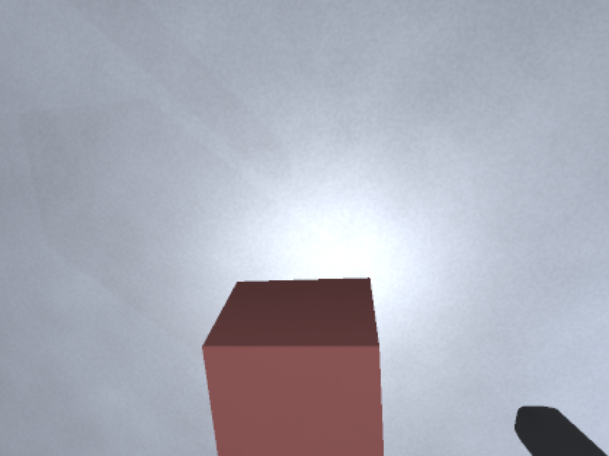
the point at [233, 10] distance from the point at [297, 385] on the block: 2.9 inches
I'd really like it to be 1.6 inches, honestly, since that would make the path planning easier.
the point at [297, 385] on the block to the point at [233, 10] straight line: 2.9 inches
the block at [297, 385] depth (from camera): 3.4 inches
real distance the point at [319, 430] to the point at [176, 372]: 2 inches
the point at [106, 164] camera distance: 4.4 inches
